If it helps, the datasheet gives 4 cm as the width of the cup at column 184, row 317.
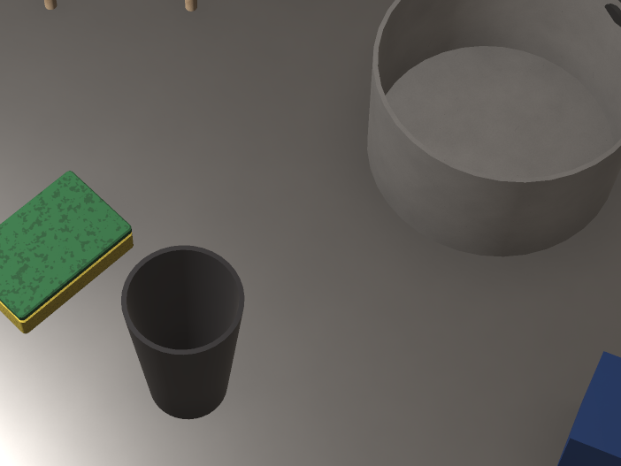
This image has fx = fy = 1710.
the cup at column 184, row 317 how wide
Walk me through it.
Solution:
True size = 4.0 cm (as stated)
Answer: 4.0 cm
